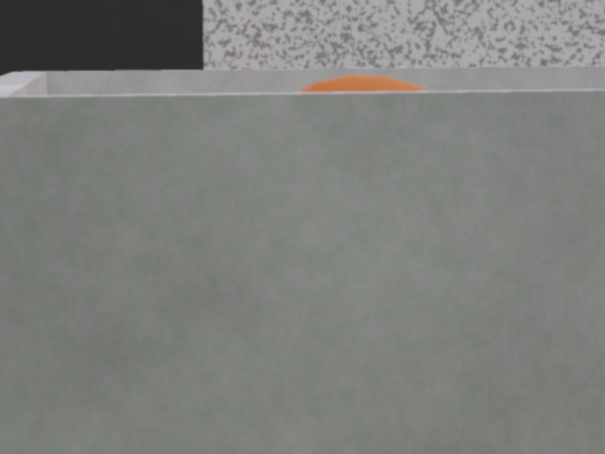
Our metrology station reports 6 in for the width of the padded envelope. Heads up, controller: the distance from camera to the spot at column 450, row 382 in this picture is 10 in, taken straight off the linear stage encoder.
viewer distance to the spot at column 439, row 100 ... 10 in
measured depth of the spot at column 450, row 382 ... 10 in
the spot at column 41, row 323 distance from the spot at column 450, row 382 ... 2 in
